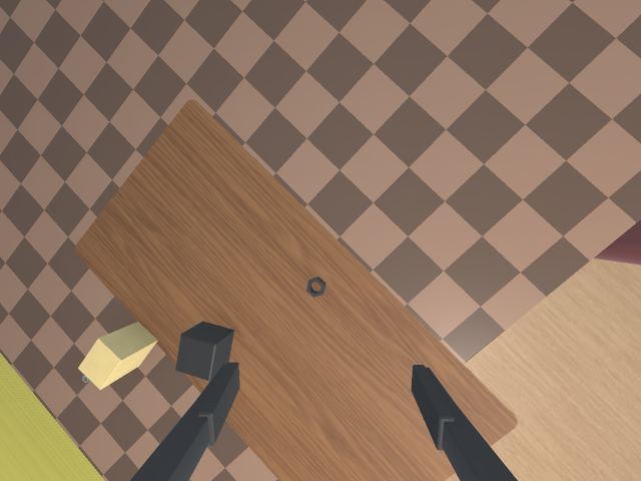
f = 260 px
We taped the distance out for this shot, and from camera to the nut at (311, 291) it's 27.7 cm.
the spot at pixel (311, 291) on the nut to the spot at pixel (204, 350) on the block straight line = 12.2 cm.
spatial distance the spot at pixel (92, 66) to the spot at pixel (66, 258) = 23.6 cm.
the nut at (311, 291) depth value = 27.7 cm.
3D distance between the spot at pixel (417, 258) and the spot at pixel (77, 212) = 40.8 cm.
